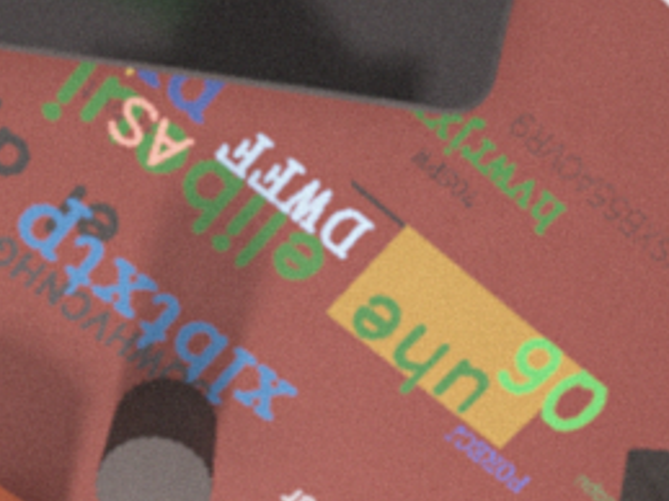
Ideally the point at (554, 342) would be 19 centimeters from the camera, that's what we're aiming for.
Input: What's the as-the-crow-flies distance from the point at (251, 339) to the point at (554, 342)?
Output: Roughly 8 centimeters.
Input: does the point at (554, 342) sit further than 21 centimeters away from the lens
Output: Yes.
